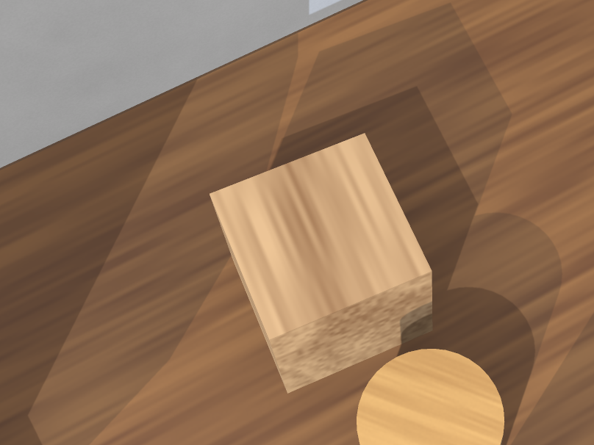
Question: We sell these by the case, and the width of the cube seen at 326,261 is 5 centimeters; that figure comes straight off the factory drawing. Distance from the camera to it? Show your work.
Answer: True size ~ 5.0 cm (your figure)
Edges: (247, 293), (410, 227)
Size in pixels = sqrt((410 - 247)**2 + (293 - 227)**2) = 176 px
Focal length ~ 1280 px
Distance = focal length * true size / size in pixels = 1280 * 5.0 / 176 = 36.4 cm
